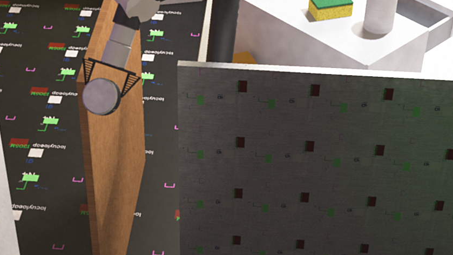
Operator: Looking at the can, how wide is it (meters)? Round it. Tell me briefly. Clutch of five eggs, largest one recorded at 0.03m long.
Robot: I'd estimate 0.1m.
